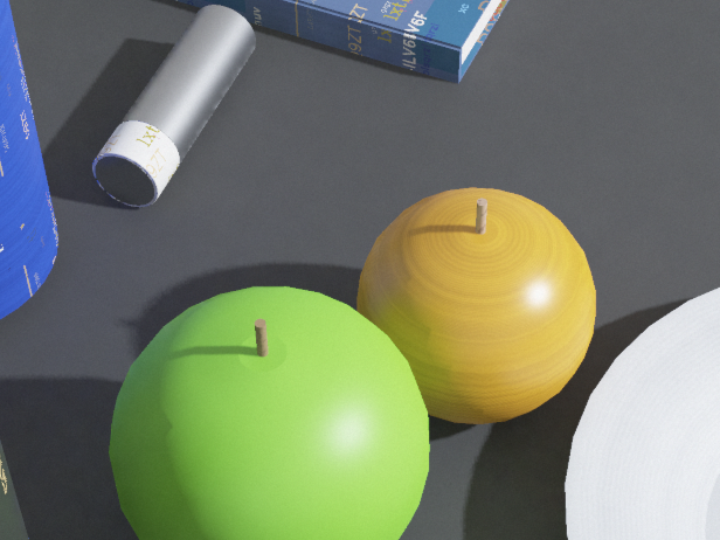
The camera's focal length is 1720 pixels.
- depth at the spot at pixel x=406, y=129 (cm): 52.3
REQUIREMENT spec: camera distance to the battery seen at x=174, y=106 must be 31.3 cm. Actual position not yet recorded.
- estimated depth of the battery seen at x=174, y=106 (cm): 50.2
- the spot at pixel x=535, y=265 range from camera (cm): 41.5
